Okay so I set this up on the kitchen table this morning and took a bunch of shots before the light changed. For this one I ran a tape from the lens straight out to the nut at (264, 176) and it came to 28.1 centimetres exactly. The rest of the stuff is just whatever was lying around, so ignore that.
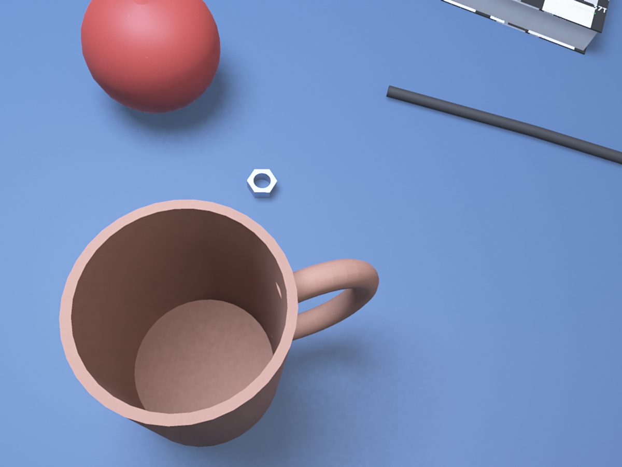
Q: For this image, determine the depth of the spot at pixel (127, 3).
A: 24.4 centimetres
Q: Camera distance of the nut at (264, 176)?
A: 28.1 centimetres
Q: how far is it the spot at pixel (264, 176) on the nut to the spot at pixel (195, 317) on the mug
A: 7.9 centimetres
